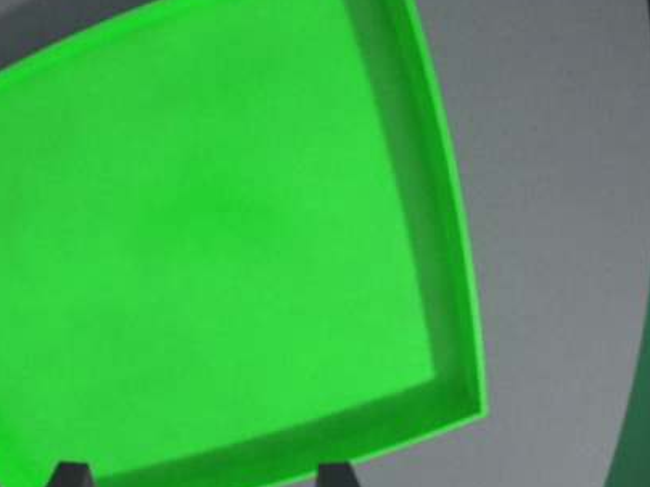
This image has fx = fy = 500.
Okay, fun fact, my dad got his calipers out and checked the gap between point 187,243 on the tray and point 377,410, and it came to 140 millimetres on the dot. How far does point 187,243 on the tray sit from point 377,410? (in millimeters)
140
